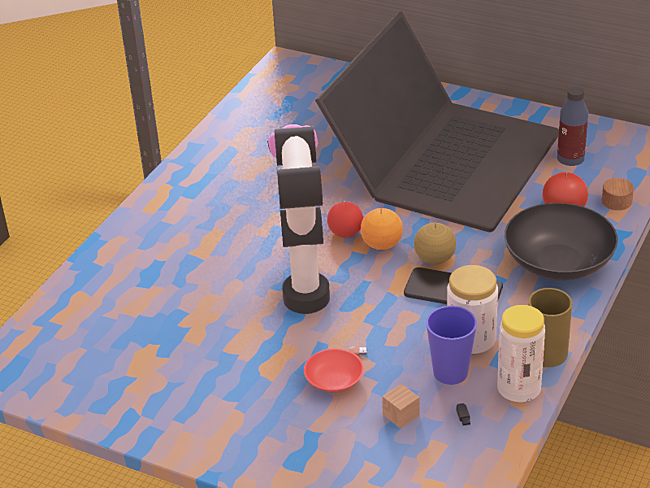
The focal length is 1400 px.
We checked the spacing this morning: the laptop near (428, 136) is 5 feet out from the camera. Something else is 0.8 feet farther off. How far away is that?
5.8 feet.
